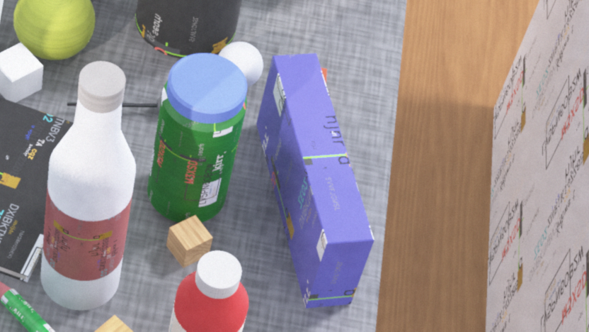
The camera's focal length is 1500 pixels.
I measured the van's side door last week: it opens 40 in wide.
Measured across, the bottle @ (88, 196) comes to 2 in.
